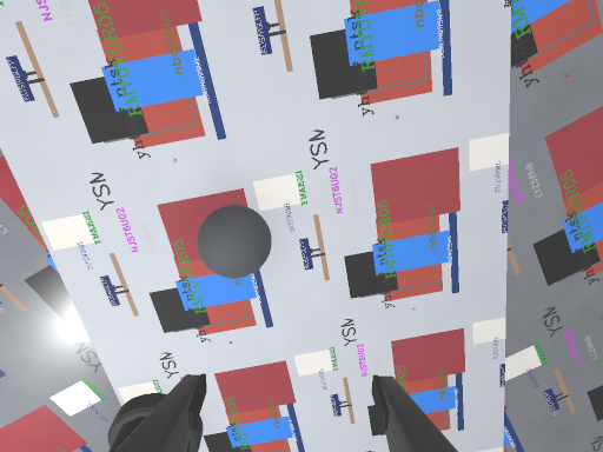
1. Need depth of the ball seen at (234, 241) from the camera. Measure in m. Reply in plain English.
Close to 0.253 metres.
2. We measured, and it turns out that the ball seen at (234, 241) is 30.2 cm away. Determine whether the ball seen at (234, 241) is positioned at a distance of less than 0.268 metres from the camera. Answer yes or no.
No
